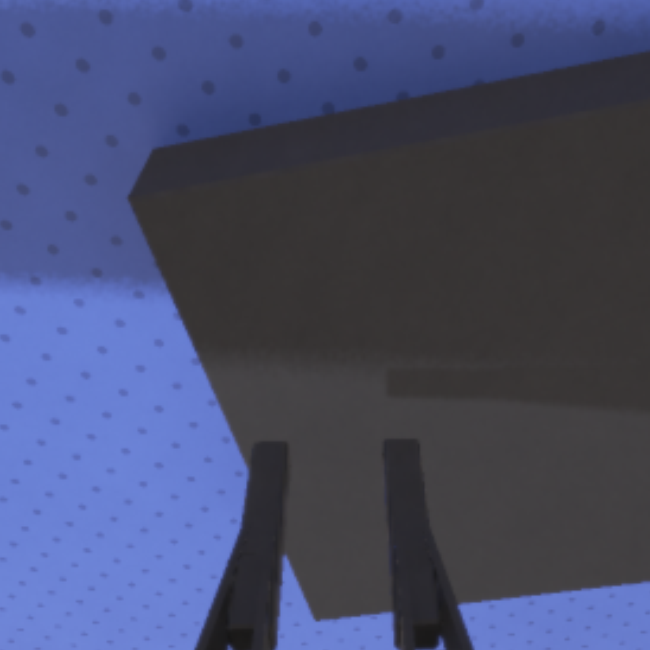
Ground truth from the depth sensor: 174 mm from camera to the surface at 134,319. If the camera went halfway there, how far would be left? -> That comes to 87 mm.
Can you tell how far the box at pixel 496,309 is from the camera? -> Depth: 140 mm.
